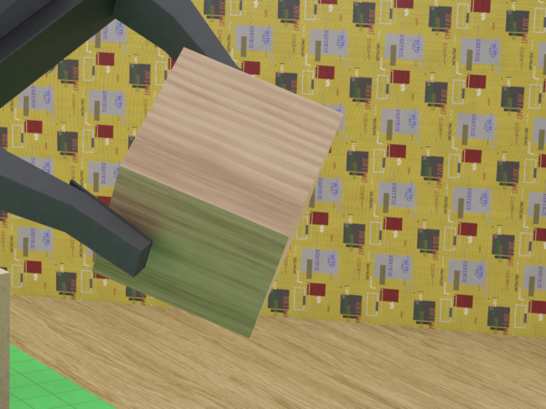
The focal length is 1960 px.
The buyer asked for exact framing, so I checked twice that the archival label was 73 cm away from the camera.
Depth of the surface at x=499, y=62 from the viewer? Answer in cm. 433.2 cm
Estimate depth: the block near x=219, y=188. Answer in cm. 51.6 cm
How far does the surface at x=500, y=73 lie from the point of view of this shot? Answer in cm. 433.7 cm
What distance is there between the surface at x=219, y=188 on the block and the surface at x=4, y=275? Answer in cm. 53.4 cm
